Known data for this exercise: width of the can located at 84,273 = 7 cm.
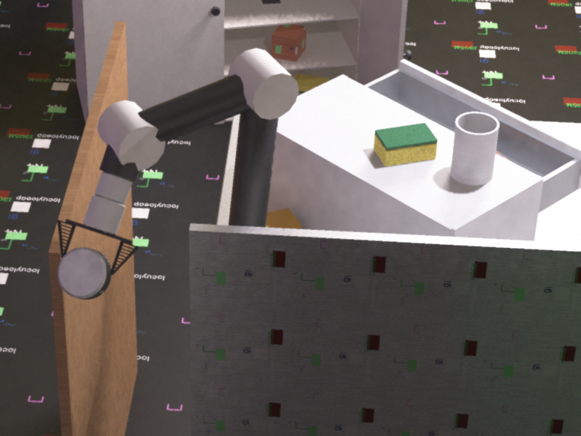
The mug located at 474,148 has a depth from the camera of 227 cm.
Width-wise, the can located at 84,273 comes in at 7 cm.
